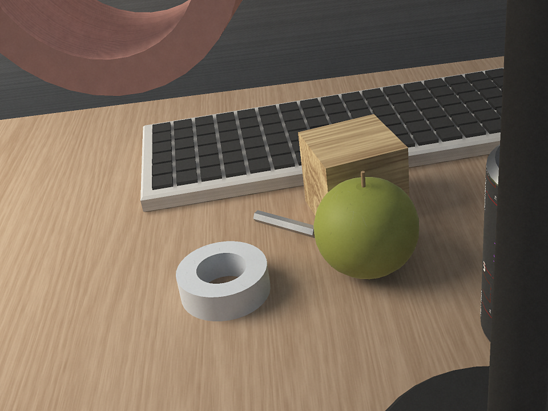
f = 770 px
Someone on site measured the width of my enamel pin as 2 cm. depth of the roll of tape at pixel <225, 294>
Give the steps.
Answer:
True span ~ 5.6 cm
Opposite edges: (179, 291), (268, 271)
Span in the image = sqrt((268 - 179)**2 + (291 - 271)**2) = 91 px
Depth = focal length * true span / span in the image = 770 * 5.6 / 91 = 47.4 cm
